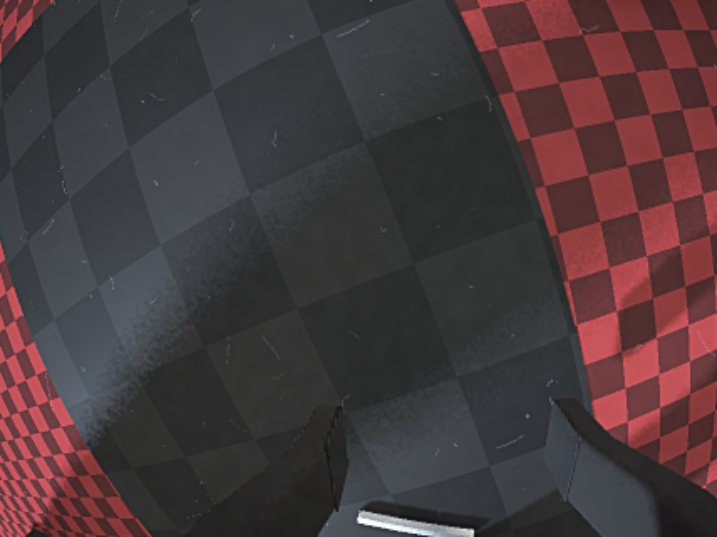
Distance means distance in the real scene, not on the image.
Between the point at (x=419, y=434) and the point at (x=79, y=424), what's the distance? 177 millimeters
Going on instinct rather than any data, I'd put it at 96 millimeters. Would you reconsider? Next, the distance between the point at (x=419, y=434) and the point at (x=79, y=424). 177 millimeters
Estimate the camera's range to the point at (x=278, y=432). 140 millimeters
